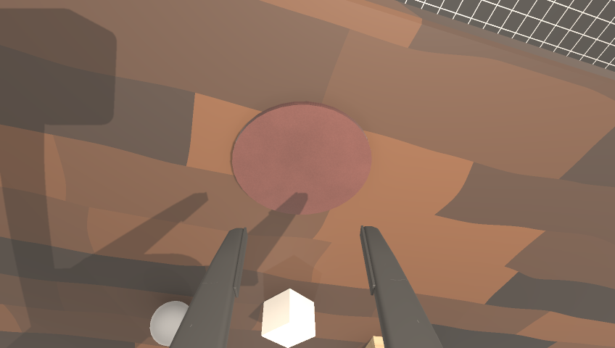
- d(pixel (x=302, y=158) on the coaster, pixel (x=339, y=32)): 7.6cm
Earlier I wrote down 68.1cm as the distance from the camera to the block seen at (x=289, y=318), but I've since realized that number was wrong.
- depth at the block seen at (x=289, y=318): 28.5cm
